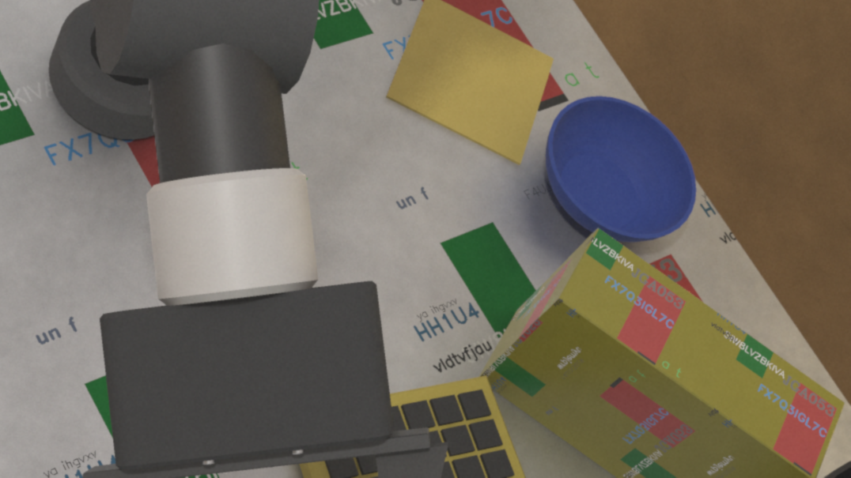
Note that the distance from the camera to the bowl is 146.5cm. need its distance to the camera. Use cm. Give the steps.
Distance from the camera ≈ 146.5 cm (given)
No estimate is needed, so the answer is 146.5 cm.
